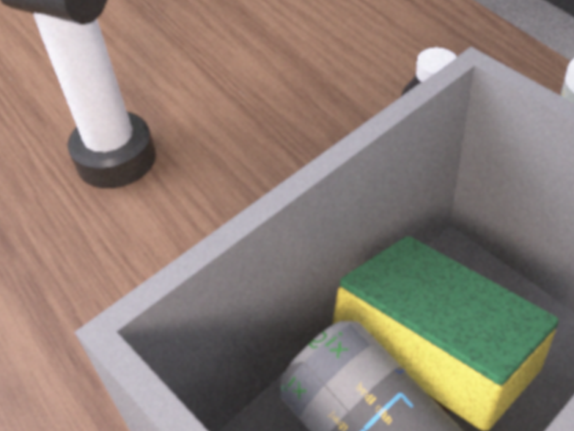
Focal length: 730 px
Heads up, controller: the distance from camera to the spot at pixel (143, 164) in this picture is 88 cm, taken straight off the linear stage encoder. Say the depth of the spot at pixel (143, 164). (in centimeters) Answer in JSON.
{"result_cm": 88}
